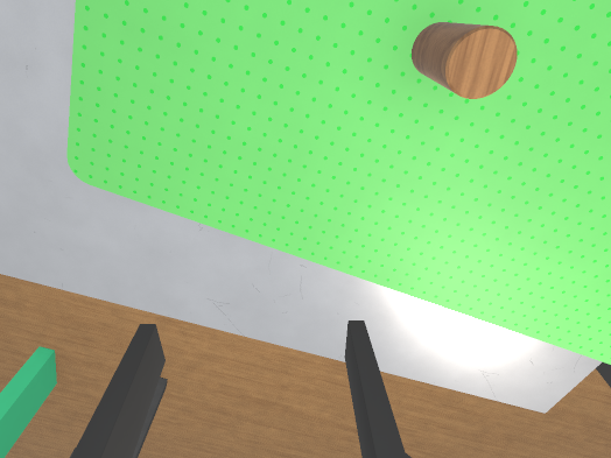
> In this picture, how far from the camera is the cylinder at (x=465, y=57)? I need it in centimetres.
The range from the camera to the cylinder at (x=465, y=57) is 15.2 cm.
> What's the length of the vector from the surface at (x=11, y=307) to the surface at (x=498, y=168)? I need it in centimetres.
Taking depth into account, the surface at (x=11, y=307) and the surface at (x=498, y=168) are 182.7 cm apart.
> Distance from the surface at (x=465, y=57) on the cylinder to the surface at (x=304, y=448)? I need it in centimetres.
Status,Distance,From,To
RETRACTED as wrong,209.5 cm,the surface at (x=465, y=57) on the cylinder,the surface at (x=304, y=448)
Going straight from the surface at (x=465, y=57) on the cylinder to the surface at (x=304, y=448) covers 210.1 cm.
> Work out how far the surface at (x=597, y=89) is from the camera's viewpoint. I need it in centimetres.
The scene depth at the surface at (x=597, y=89) is 21.9 cm.
